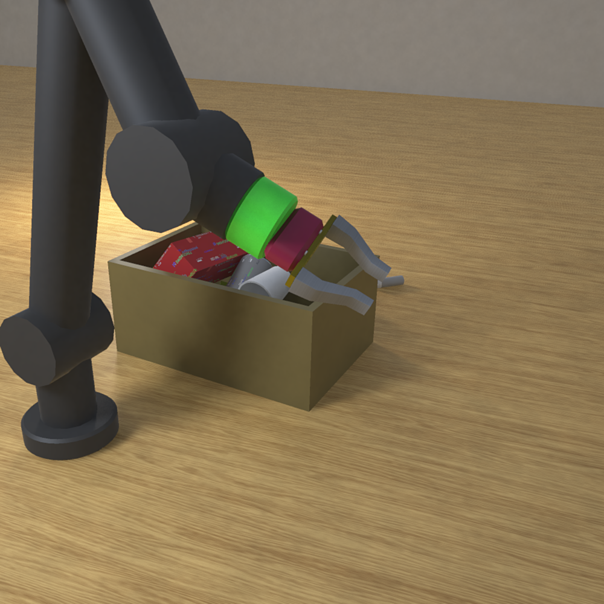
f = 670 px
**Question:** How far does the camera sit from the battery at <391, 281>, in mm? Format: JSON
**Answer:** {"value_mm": 1452}

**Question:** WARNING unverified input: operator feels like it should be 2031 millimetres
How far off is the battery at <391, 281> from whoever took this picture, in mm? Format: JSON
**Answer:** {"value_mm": 1452}

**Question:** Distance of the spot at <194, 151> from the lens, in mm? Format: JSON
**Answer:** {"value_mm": 591}

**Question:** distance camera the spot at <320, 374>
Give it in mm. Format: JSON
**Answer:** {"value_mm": 1028}

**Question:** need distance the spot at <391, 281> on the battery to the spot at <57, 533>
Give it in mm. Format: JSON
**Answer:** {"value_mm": 884}

